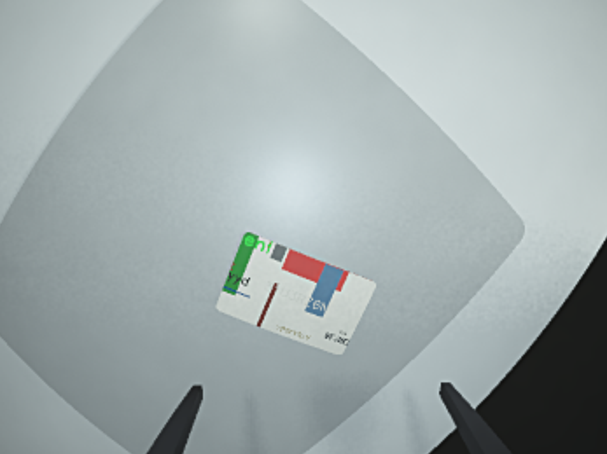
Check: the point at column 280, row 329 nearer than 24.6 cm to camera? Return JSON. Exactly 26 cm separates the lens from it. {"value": false}
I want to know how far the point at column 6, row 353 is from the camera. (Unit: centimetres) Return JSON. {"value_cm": 26.3}
